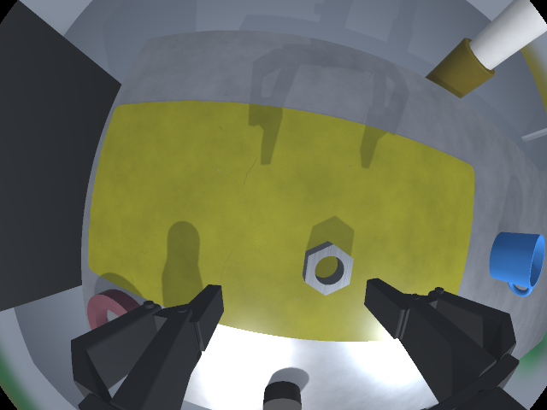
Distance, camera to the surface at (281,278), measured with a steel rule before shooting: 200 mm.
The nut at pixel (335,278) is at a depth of 185 mm.
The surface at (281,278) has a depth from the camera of 200 mm.
